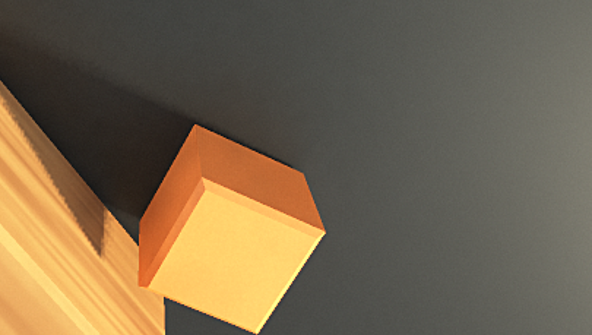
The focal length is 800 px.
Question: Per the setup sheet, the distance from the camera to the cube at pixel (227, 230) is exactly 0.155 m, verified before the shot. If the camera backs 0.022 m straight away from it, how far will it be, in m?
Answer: 0.177 m.

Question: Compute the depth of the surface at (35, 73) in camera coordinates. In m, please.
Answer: 0.162 m.

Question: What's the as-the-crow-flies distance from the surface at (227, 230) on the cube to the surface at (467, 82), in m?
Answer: 0.064 m.

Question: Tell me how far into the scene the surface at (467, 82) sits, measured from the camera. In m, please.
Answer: 0.18 m.

